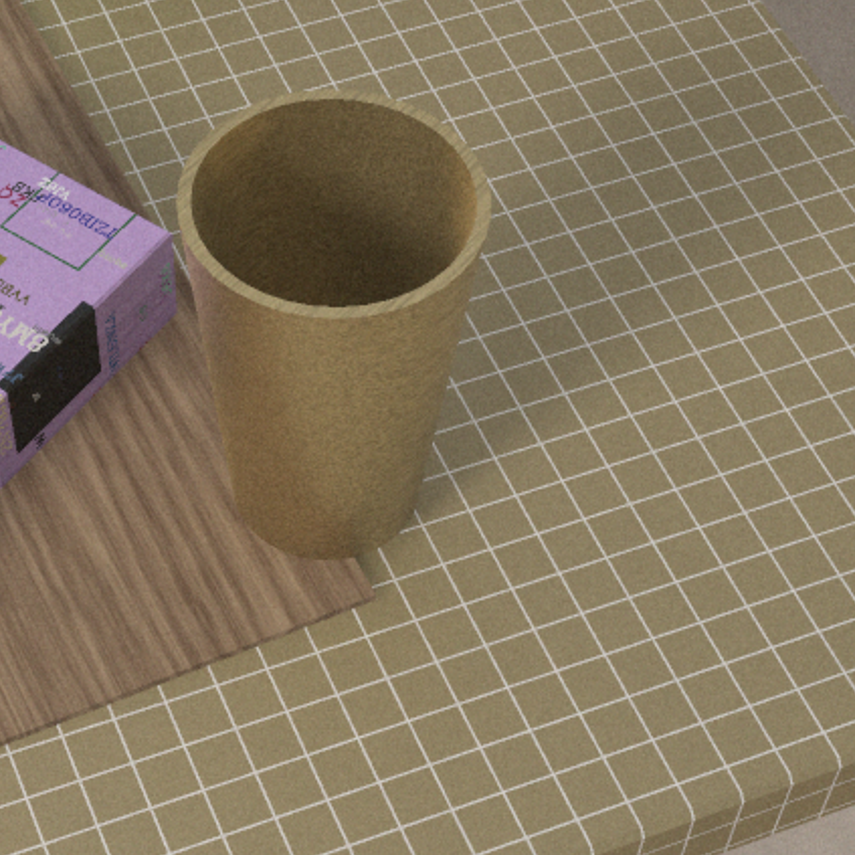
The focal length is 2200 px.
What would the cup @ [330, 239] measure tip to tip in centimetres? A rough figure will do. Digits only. 11
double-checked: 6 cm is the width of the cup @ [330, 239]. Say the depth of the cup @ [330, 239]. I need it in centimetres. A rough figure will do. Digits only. 52
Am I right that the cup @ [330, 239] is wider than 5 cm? yes
